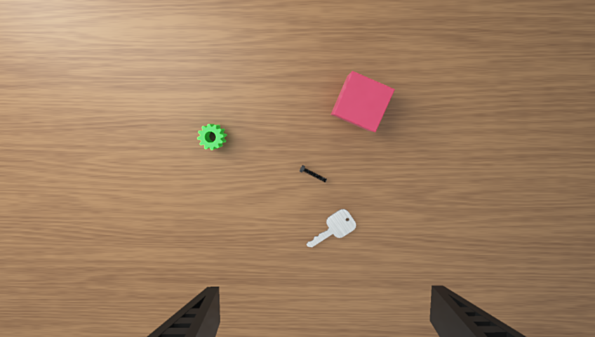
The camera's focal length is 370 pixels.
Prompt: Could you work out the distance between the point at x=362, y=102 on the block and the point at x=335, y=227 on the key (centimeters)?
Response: 13.5

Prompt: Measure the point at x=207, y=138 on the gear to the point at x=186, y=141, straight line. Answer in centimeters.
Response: 2.6

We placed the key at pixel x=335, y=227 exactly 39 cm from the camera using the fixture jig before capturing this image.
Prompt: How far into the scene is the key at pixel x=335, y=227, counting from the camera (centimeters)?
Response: 39

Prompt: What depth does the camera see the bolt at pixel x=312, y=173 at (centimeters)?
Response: 38

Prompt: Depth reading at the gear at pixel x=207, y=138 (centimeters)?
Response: 37.4

